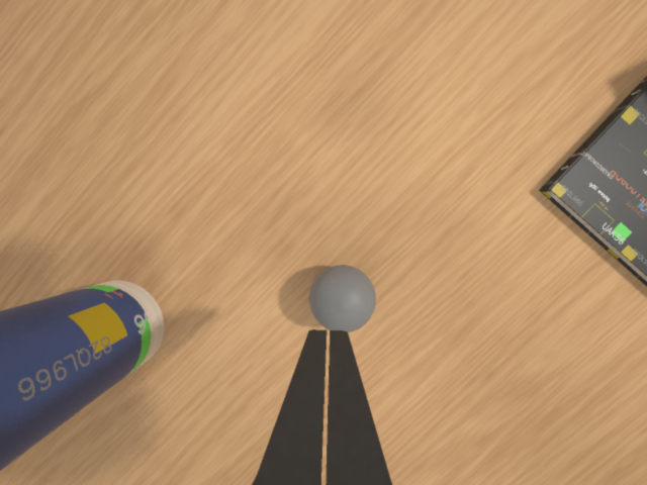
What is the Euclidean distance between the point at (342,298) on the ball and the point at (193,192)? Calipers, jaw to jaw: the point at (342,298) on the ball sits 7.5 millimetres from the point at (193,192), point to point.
It looks closer to 121 millimetres, so I'd double-check that 7.5 millimetres.
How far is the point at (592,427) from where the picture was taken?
204 millimetres
